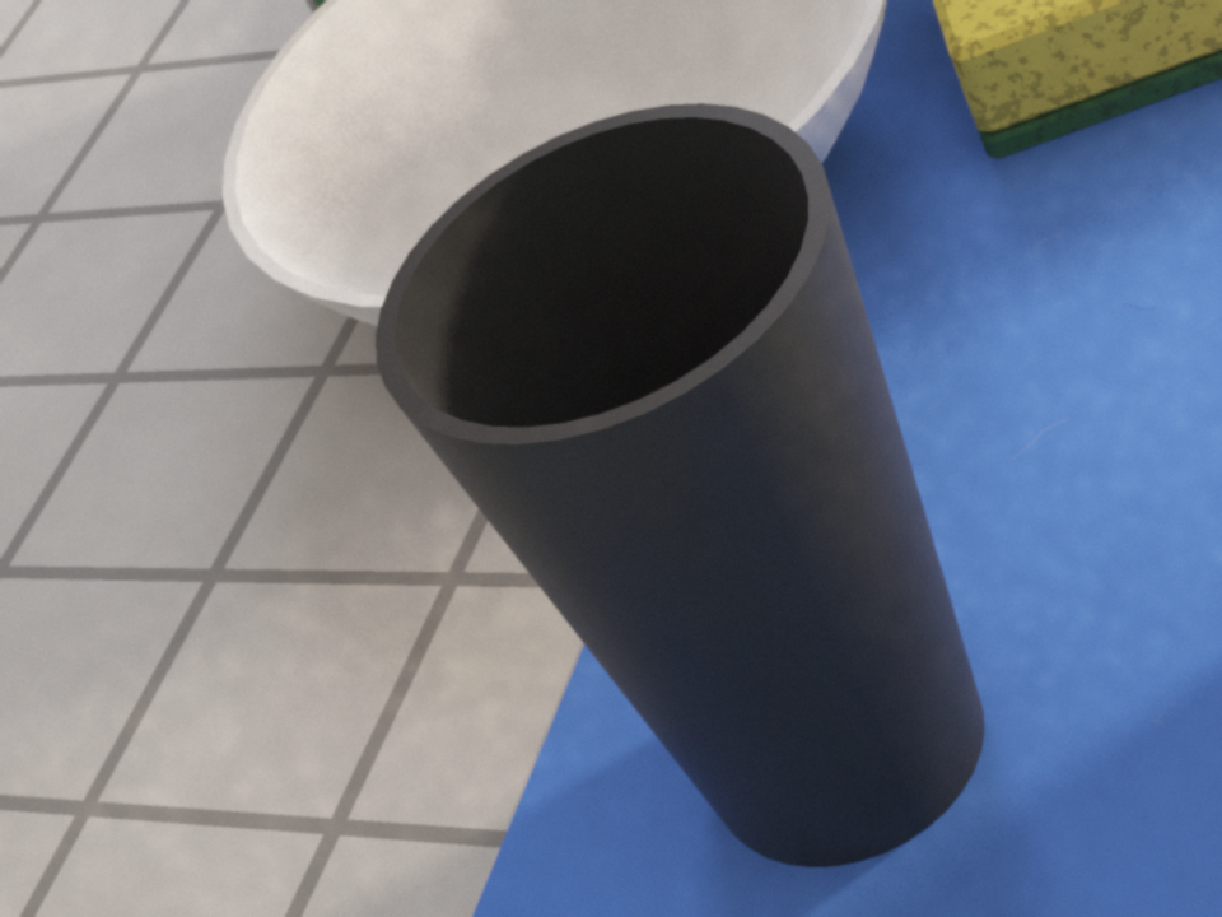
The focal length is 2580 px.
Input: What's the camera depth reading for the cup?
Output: 13.3 inches
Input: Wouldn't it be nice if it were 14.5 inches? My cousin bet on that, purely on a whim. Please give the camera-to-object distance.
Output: 13.3 inches
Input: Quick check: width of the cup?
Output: 2.3 inches
